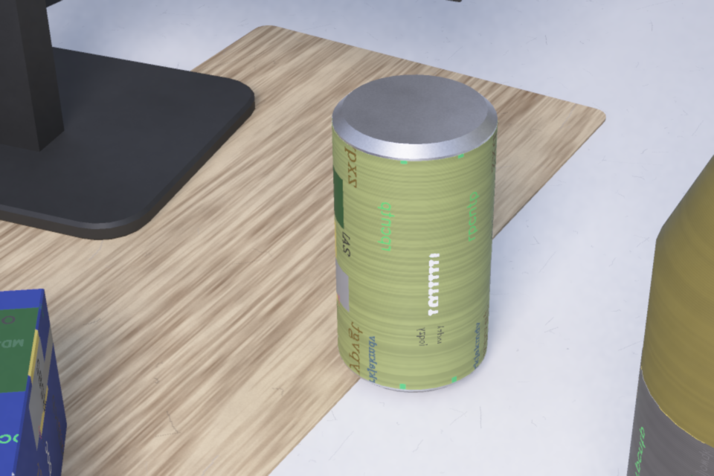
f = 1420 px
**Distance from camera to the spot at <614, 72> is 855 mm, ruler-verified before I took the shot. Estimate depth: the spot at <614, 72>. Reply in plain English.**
The z-distance from the camera to the spot at <614, 72> is 855 mm.

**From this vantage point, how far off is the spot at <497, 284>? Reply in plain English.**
The depth of the spot at <497, 284> is 674 mm.

